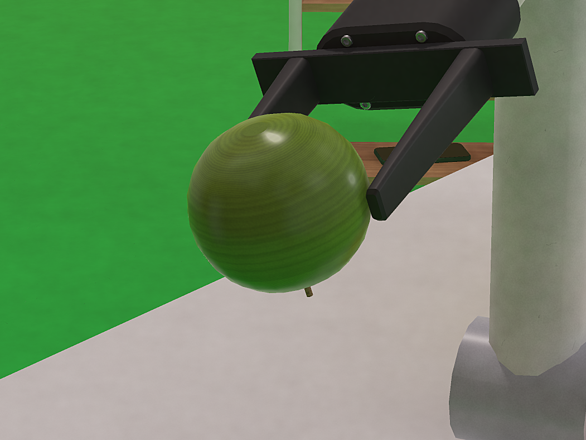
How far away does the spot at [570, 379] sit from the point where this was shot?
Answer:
1.086 m
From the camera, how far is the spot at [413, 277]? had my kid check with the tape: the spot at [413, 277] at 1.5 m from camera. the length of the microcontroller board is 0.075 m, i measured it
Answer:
1.5 m
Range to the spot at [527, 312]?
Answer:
1.056 m
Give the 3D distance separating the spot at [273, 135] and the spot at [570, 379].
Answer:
0.382 m
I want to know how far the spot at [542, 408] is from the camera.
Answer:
1.065 m
